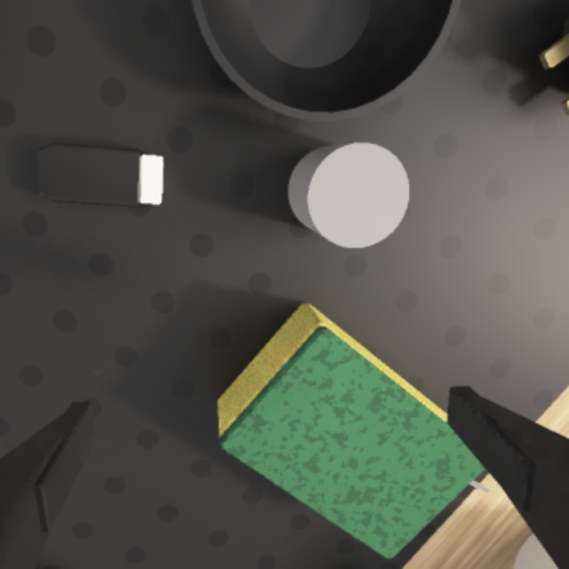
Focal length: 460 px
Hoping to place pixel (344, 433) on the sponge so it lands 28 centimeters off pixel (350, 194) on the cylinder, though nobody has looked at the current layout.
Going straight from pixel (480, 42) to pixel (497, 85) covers 2 centimeters.
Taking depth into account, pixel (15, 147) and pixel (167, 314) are 9 centimeters apart.
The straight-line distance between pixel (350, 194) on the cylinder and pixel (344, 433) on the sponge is 10 centimeters.
